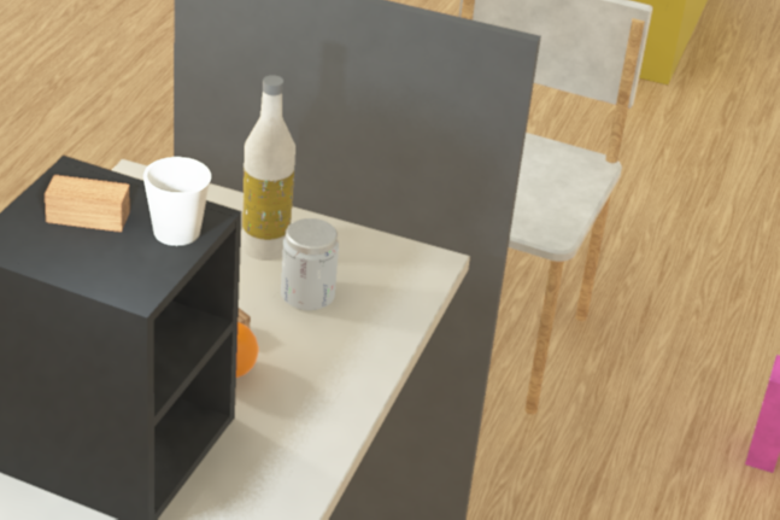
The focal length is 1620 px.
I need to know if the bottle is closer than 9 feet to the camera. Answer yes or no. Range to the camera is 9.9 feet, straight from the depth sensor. No.
